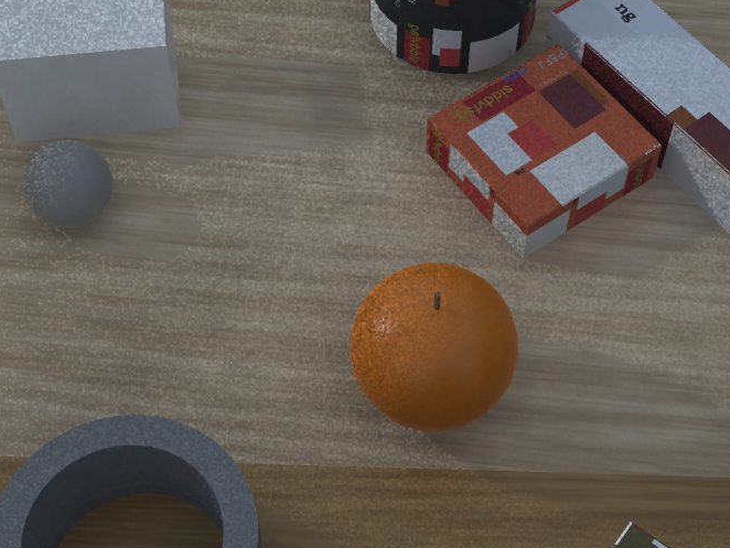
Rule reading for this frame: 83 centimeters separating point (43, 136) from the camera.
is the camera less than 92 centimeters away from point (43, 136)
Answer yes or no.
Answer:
yes
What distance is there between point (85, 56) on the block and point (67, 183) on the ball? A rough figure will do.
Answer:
around 7 centimeters
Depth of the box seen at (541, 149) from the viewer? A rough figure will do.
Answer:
around 79 centimeters
